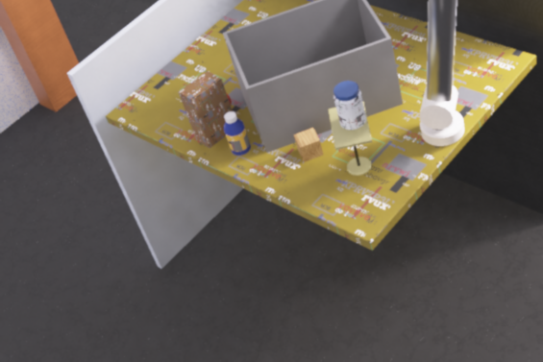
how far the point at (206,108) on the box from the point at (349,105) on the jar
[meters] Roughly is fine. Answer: 0.4
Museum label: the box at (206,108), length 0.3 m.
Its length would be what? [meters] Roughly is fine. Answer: 0.3
